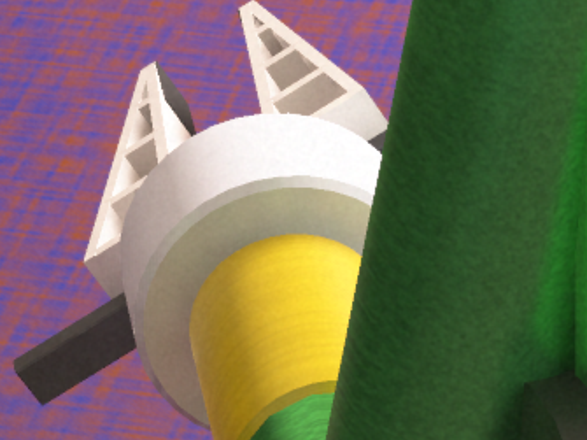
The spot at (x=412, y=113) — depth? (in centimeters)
65.2 cm
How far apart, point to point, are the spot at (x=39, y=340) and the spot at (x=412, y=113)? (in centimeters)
42.6 cm
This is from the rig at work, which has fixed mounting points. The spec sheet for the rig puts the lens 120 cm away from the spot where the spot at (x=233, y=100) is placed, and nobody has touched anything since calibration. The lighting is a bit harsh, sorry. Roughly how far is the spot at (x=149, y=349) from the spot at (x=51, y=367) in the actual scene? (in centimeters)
4.5 cm
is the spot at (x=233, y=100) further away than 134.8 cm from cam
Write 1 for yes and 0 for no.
0
